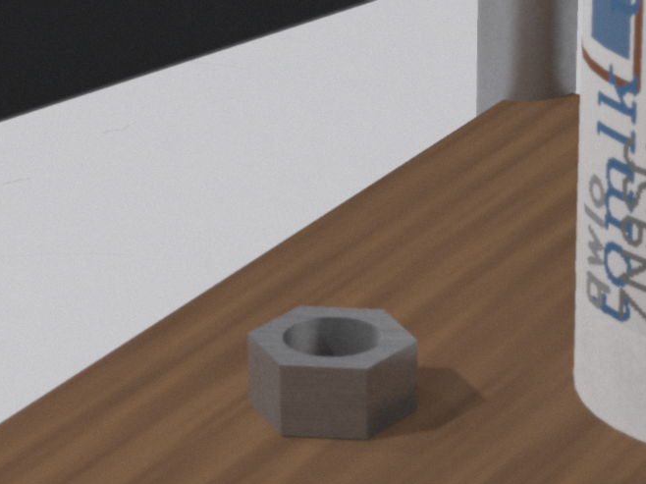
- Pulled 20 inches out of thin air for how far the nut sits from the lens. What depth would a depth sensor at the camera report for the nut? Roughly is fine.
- 18 inches
